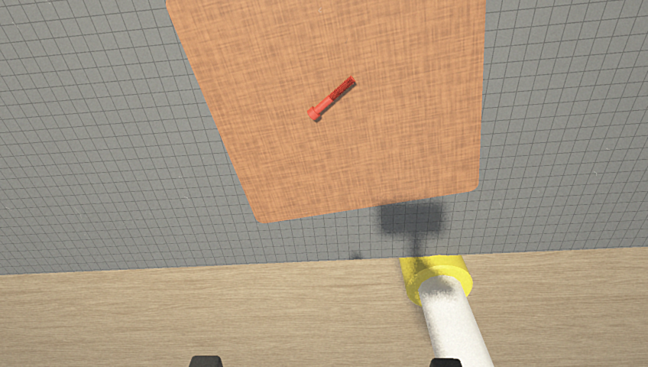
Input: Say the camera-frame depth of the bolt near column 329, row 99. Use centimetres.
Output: Around 32 cm
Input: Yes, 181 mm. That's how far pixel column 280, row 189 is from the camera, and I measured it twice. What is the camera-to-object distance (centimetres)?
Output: 18.1 cm
